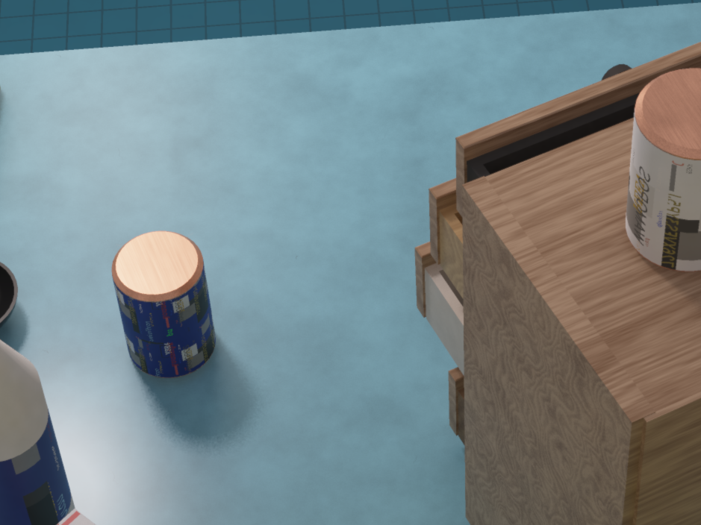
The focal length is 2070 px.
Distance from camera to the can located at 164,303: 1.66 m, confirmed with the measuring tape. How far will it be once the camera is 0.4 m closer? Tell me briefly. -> That would be 1.26 m.
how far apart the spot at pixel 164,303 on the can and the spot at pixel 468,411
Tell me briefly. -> Straight line: 0.29 m.
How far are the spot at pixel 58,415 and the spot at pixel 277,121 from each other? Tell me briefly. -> 0.37 m
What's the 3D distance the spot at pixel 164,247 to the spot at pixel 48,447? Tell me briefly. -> I get 0.22 m.
